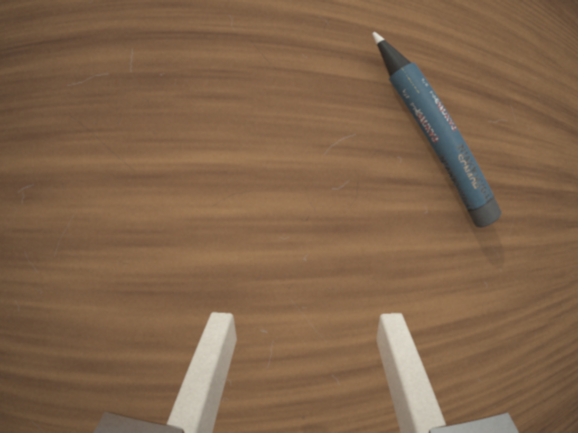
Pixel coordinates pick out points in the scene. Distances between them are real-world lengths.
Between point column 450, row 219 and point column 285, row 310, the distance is 93 mm.
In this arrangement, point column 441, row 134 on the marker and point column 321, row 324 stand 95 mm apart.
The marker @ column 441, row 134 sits 128 mm from the camera.
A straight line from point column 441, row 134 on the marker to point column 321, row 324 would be 95 mm long.
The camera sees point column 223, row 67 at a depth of 123 mm.
